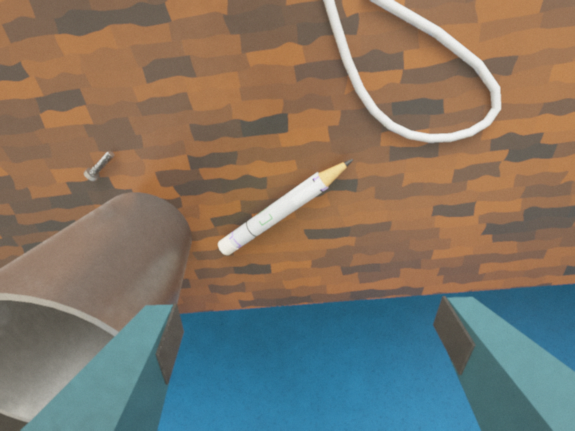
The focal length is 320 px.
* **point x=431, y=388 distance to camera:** 0.519 metres.
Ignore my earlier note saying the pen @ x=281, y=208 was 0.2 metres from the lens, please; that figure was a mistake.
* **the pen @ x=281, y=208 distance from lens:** 0.189 metres.
